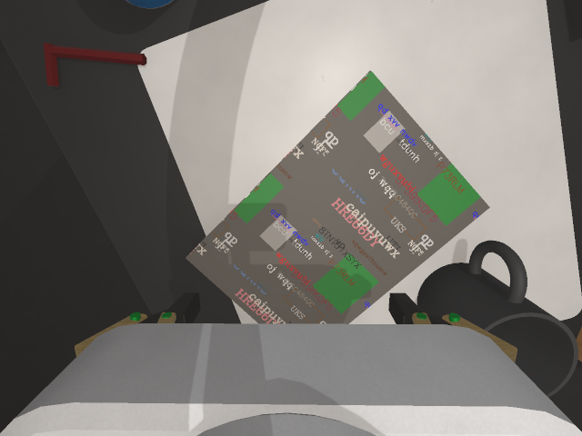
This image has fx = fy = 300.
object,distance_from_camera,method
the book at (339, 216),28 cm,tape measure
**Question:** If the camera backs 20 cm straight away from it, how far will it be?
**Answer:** 48 cm

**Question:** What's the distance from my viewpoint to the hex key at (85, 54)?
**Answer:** 26 cm

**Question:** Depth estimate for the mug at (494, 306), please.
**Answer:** 22.6 cm

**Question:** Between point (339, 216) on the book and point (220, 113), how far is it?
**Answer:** 14.5 cm

